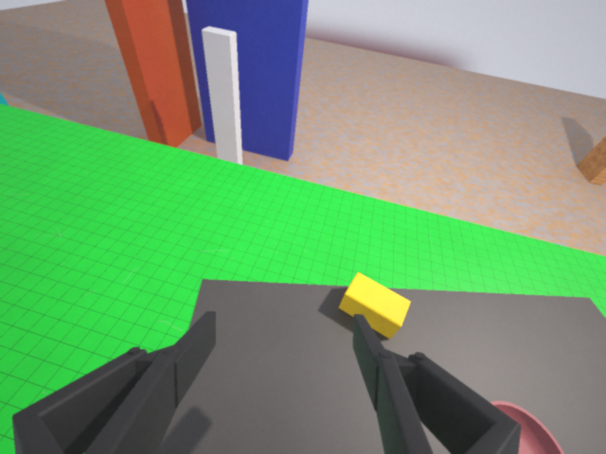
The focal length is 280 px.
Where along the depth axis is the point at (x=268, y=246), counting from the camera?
About 0.385 m.

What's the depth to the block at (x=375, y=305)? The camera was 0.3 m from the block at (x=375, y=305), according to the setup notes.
0.3 m, going by the figure you gave.

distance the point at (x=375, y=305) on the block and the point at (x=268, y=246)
It comes to 0.162 m.

